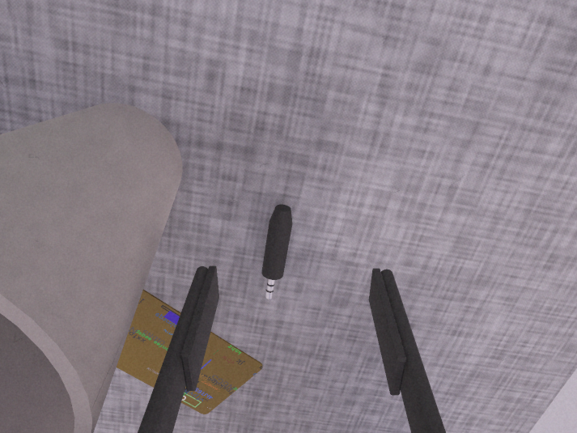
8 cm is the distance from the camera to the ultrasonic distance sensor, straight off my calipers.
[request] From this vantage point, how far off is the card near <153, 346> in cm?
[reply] 21 cm
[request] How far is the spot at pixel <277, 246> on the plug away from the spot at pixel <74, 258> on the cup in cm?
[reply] 10 cm
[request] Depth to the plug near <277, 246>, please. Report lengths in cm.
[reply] 18 cm
